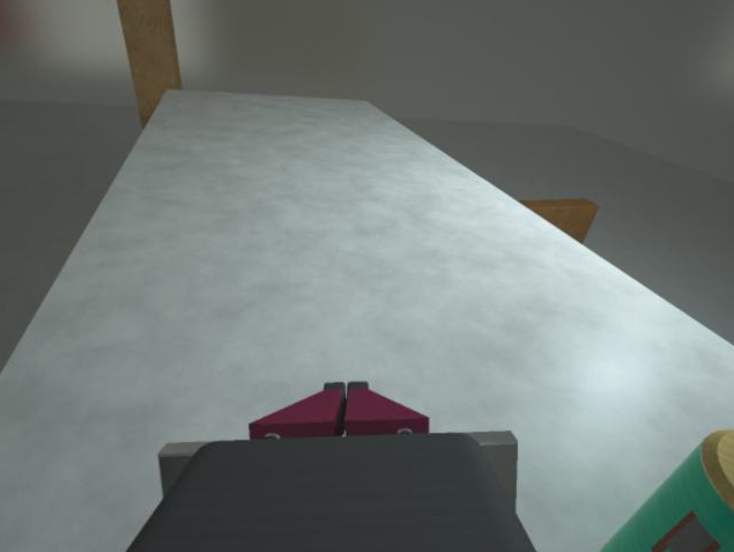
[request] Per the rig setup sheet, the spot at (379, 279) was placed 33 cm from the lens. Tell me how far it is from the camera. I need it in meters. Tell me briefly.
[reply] 0.33 meters from the camera.
